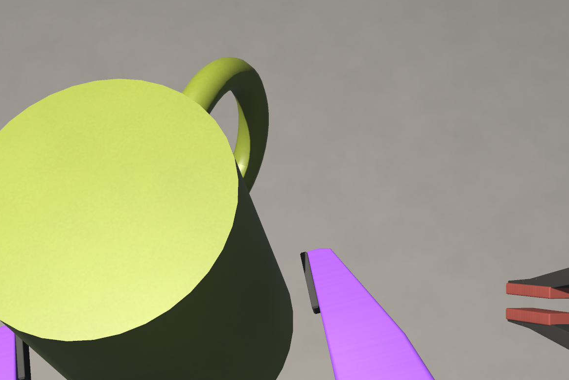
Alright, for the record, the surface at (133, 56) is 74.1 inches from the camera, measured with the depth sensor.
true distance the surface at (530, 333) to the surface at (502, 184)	10.6 inches
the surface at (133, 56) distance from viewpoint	74.1 inches
